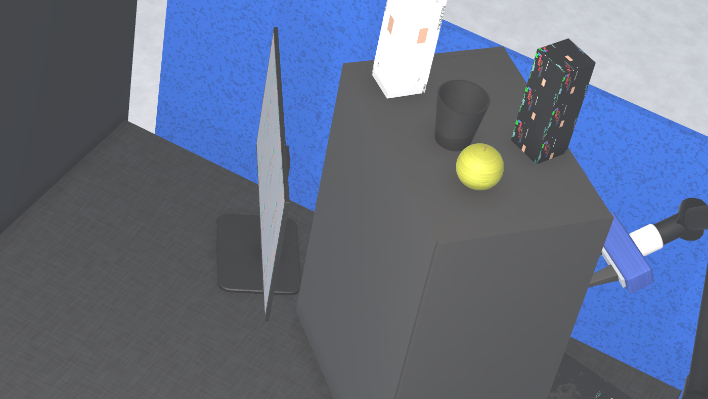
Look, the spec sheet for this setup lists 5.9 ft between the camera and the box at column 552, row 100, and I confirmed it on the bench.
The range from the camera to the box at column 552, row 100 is 5.9 ft.
